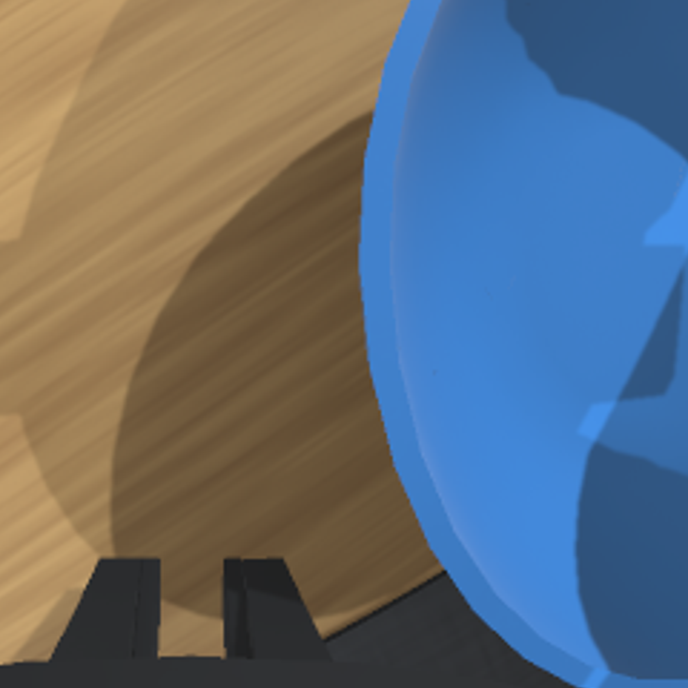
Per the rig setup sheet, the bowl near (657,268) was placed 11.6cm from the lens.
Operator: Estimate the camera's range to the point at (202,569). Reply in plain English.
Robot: The depth is 10.5cm.
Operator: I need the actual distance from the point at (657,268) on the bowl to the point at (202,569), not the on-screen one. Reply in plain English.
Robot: It comes to 8.5cm.
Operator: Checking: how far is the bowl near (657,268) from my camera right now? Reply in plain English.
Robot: 11.6cm from the camera.
